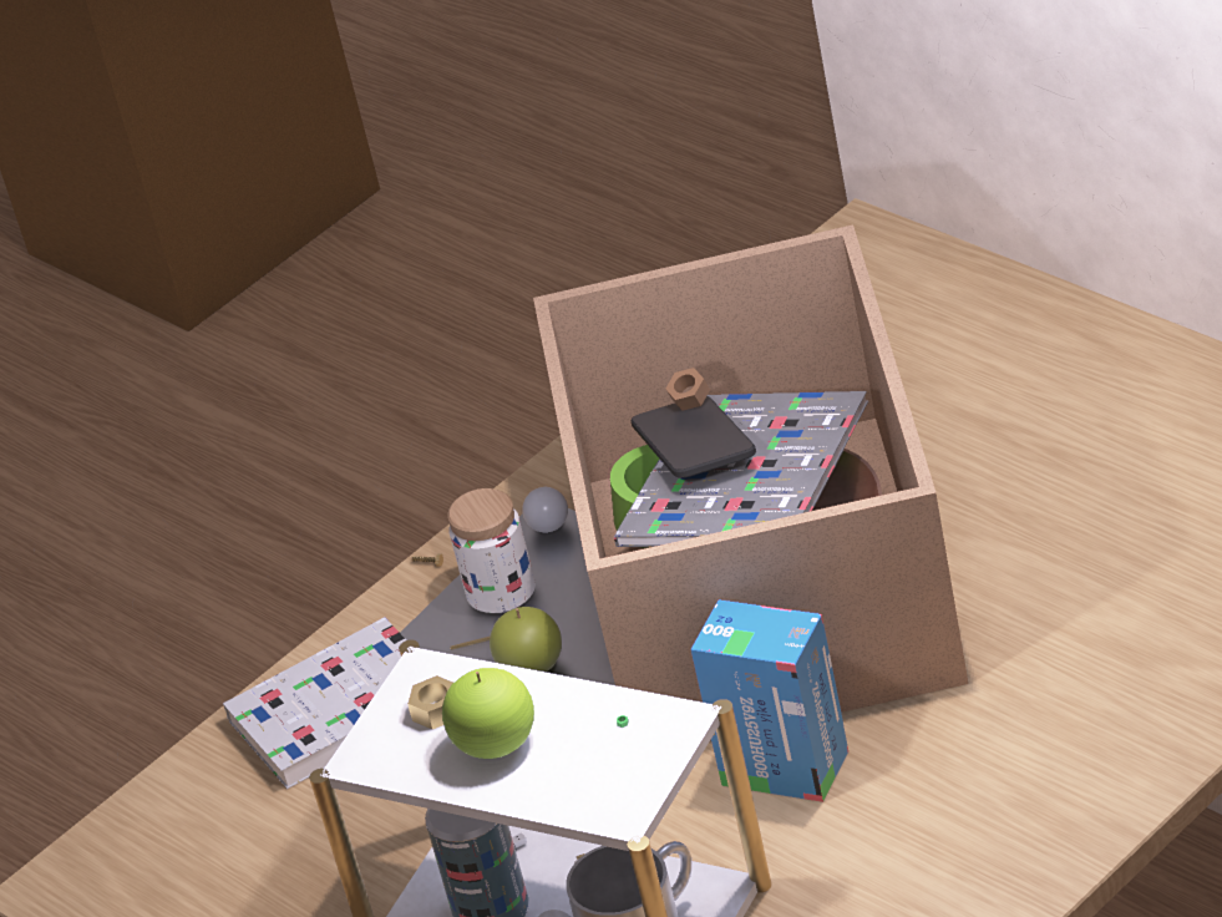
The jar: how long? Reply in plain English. Around 0.12 m, longest side.
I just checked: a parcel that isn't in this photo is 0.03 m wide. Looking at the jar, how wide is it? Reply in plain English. Roughly 0.06 m.
